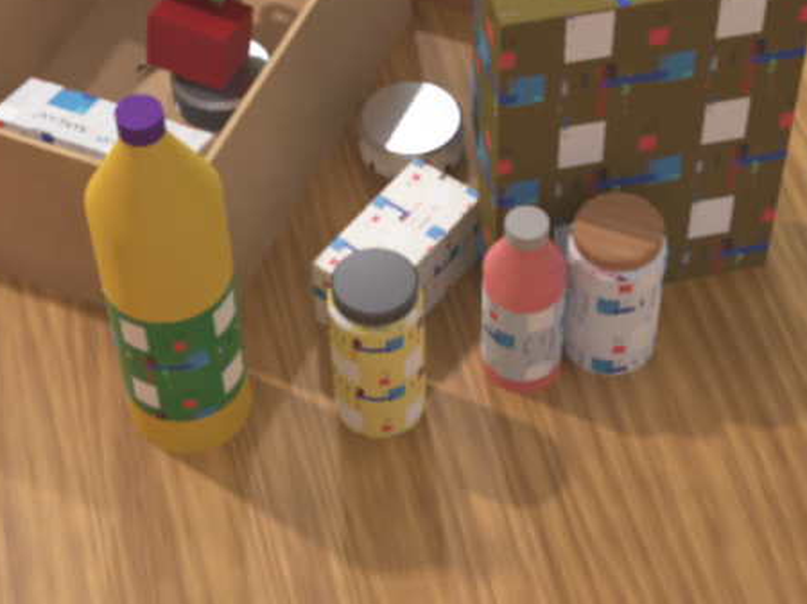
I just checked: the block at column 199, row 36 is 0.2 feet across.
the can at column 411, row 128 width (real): 0.3 feet
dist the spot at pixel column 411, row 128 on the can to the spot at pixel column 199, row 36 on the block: 0.6 feet
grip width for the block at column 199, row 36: 0.2 feet
